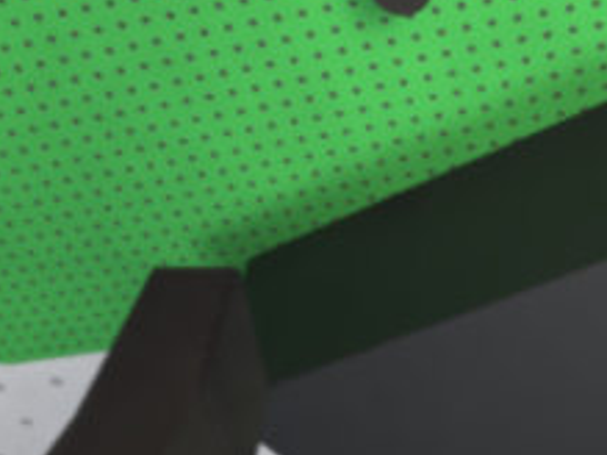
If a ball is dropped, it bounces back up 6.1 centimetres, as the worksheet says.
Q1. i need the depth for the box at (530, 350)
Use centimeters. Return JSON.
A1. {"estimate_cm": 30.2}

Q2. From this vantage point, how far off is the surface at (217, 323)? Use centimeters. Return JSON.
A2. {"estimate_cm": 8.9}

